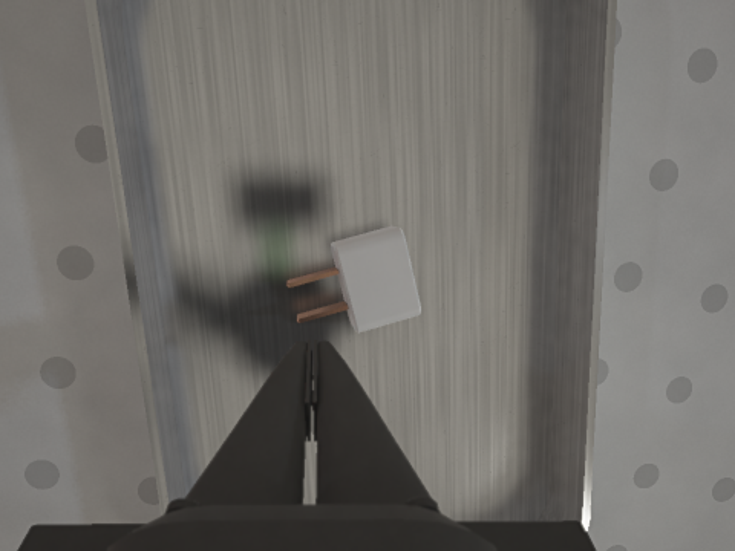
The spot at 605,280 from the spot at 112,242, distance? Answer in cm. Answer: It comes to 18.6 centimeters.
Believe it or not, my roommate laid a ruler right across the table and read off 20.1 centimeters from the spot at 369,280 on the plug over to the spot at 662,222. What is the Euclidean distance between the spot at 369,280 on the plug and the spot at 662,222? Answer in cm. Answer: I get 20.1 centimeters.
